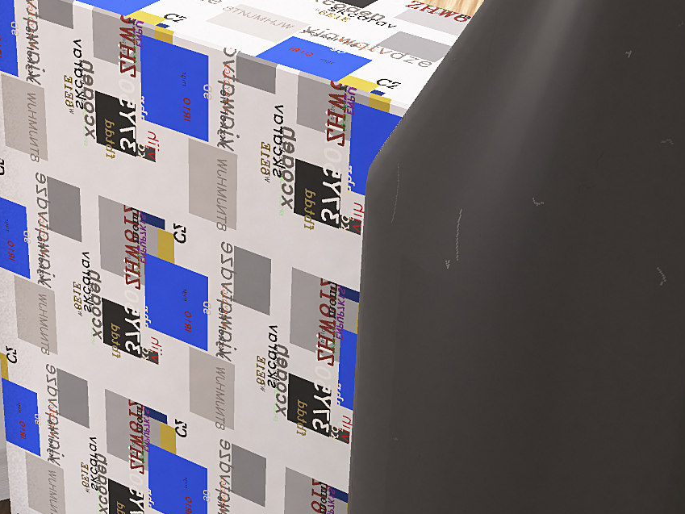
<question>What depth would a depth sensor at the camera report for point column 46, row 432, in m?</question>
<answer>0.503</answer>
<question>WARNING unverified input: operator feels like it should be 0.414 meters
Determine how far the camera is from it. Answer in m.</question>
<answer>0.503</answer>
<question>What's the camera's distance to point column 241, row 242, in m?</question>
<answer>0.427</answer>
